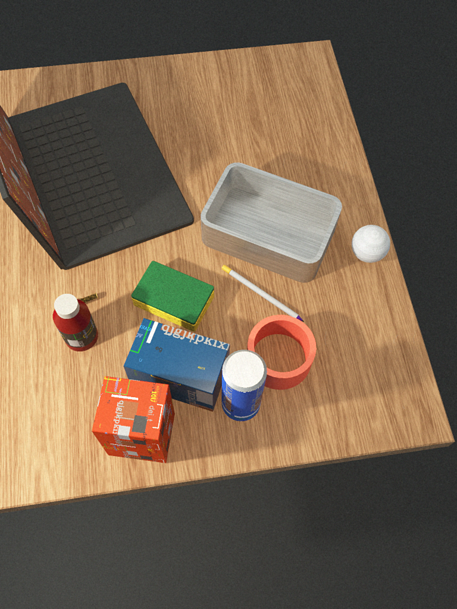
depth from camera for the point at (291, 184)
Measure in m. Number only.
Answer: 0.952
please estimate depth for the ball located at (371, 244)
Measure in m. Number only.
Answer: 0.915
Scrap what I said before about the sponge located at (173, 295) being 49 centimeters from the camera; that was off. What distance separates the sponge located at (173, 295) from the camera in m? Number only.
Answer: 0.895
